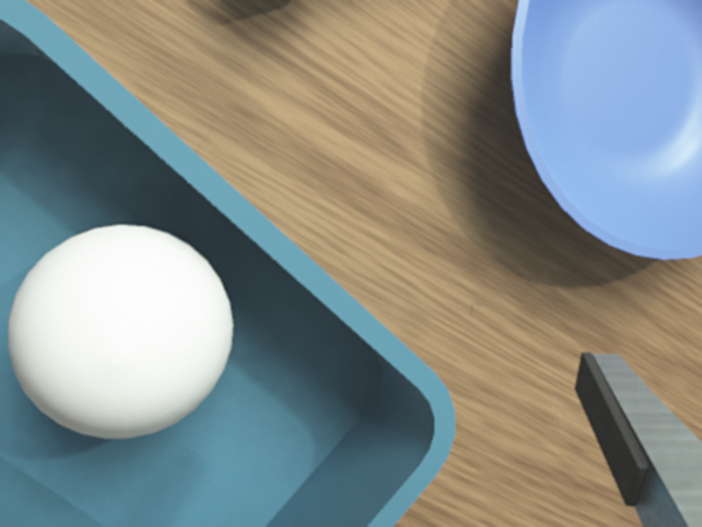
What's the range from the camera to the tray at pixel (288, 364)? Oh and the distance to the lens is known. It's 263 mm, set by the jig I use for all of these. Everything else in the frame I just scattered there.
263 mm
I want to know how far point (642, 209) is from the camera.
281 mm
